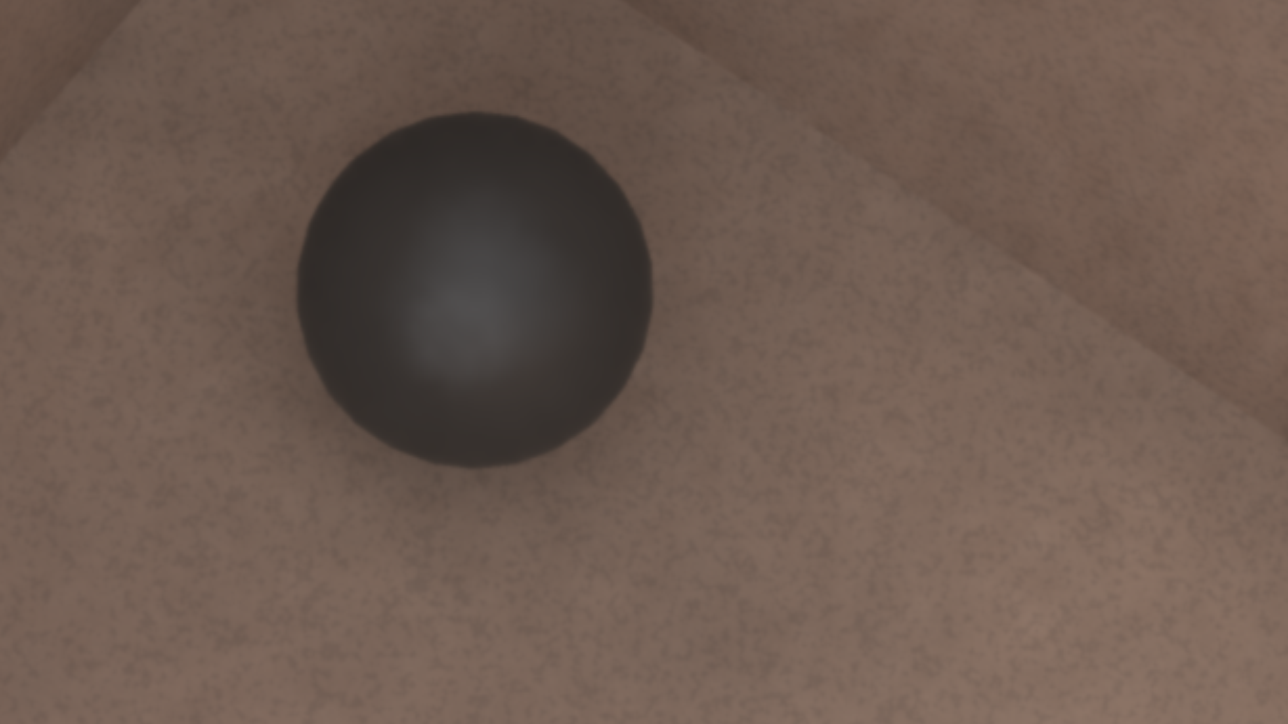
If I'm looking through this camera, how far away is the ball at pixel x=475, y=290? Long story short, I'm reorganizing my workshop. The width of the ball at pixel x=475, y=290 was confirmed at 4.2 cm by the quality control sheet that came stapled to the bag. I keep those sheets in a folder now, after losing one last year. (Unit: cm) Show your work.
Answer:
True size = 4.2 cm, as given
Edge pixels: (296, 290), (651, 290)
Apparent size = 651 - 296 = 355 px
Focal length: about 4630 px
Distance = focal length * true size / apparent size = 4630 * 4.2 / 355 = 54.8 cm
